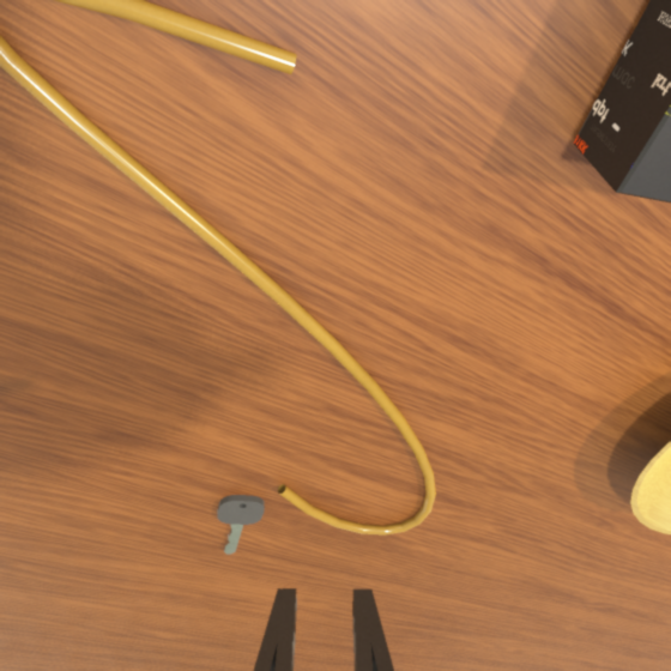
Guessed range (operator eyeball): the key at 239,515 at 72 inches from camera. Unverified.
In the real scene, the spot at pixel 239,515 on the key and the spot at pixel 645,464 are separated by 8.3 inches, point to point.
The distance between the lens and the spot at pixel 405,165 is 6.8 inches.
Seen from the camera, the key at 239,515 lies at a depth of 11.5 inches.
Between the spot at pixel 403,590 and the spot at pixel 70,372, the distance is 10.6 inches.
